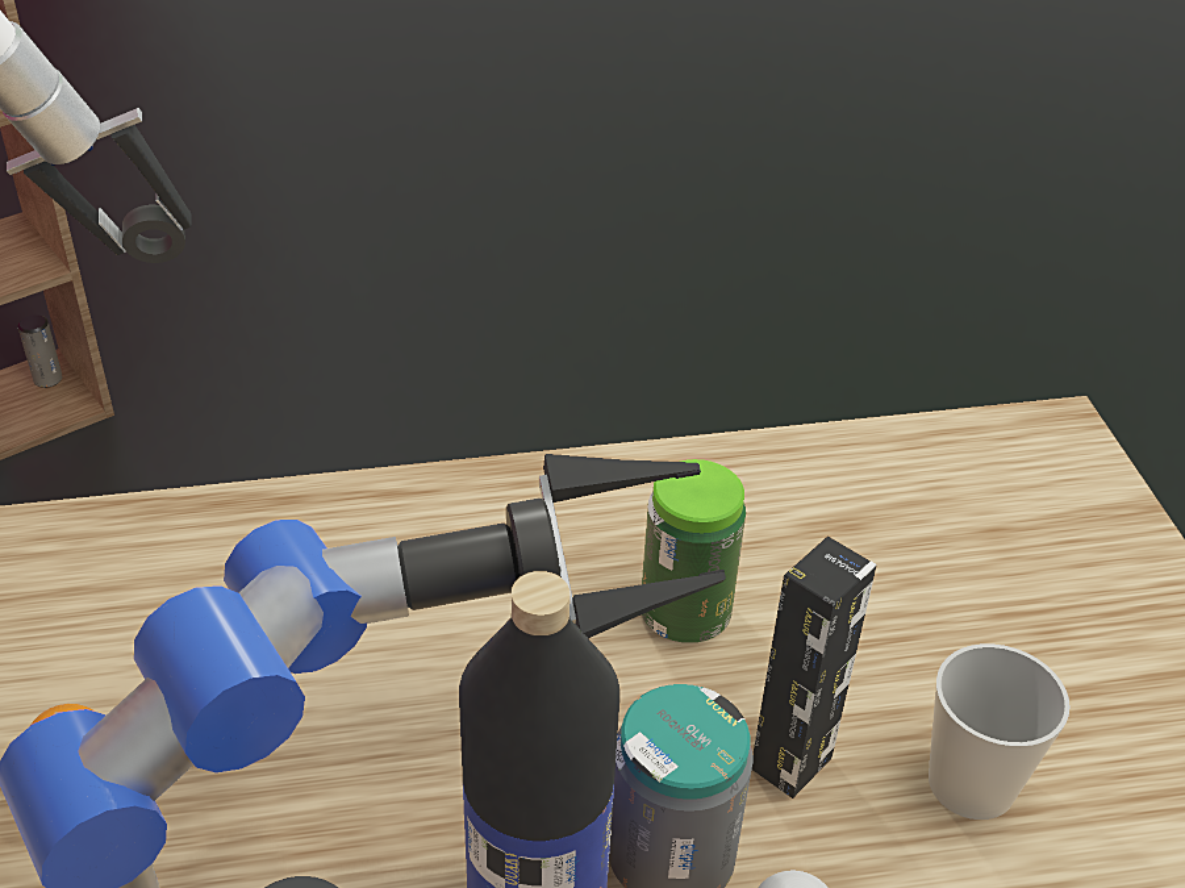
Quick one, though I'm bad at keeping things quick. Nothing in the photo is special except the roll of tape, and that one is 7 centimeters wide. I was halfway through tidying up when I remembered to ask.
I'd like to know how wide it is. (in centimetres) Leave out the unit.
7

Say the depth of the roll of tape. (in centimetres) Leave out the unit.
174.3

